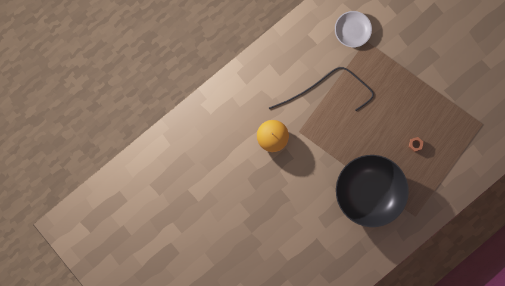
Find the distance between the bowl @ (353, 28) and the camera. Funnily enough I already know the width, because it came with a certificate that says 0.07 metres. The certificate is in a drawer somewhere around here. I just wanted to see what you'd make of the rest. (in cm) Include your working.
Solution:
Real size = 7.0 cm, as given
Edges: (340, 16), (366, 42)
Apparent size = √((366 - 340)² + (42 - 16)²) = 37 px
Focal length ≈ 1090 px
Depth = focal length × real size / apparent size = 1090 × 7.0 / 37 = 206.2 cm
